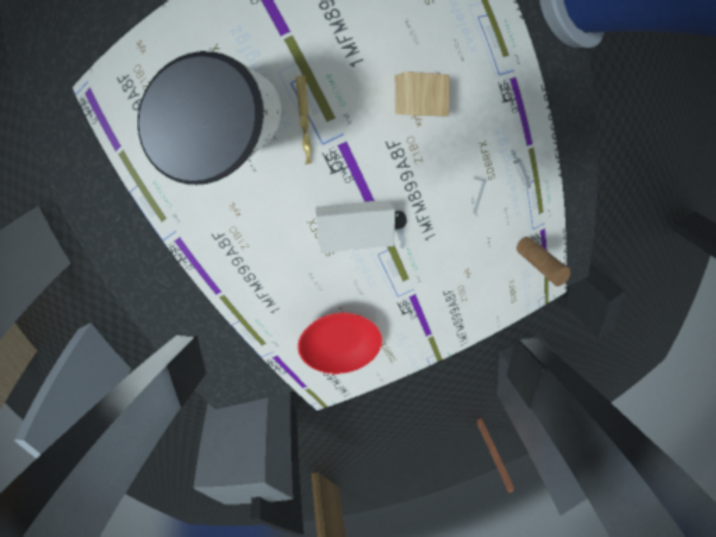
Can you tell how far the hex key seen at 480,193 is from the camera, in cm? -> Around 28.8 centimeters
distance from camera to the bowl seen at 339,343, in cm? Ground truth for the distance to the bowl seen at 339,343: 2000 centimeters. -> 2000 centimeters can't be right. It looks like about 35.8 centimeters.
